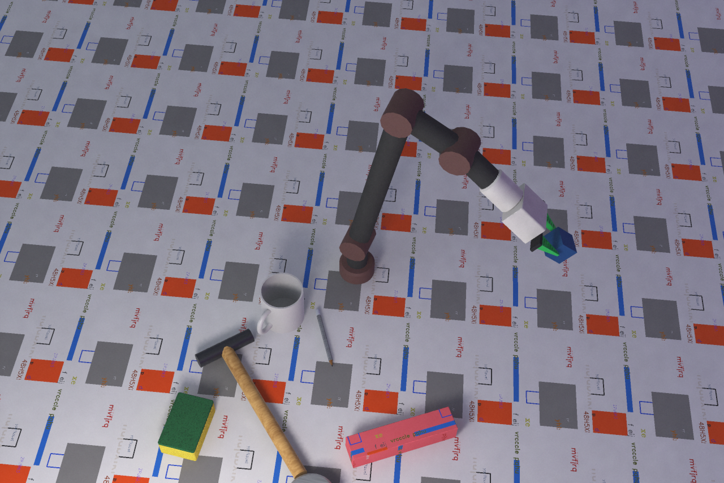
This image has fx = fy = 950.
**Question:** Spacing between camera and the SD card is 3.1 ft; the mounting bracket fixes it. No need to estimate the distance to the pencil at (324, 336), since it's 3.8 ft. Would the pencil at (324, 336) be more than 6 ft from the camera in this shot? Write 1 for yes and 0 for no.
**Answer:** 0

